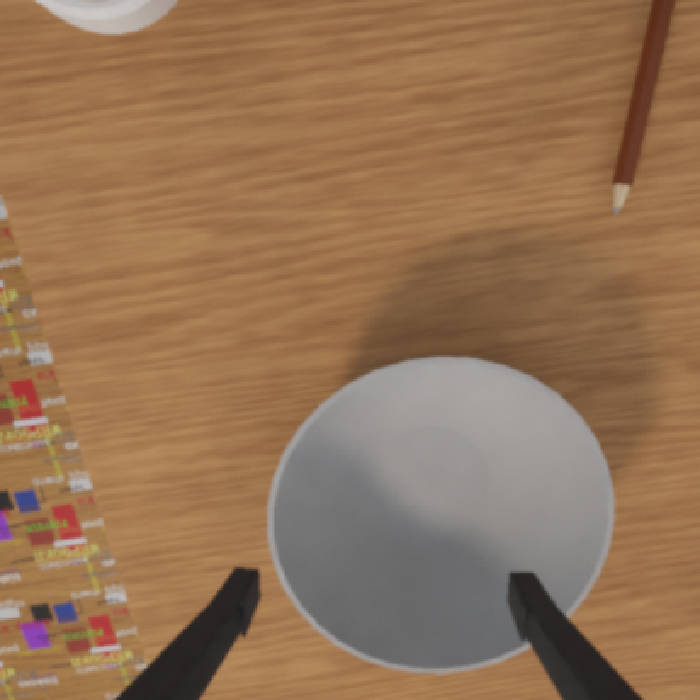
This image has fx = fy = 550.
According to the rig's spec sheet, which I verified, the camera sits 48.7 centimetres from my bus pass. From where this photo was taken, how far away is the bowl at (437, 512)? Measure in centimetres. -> 32.1
